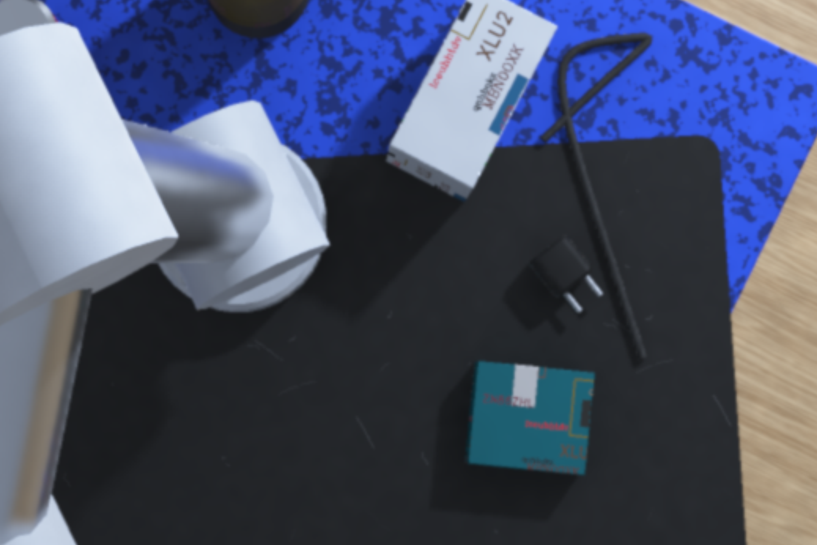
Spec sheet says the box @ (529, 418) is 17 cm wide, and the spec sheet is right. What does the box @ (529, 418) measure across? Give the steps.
True span ≈ 17.0 cm (as stated)
Answer: 17.0 cm
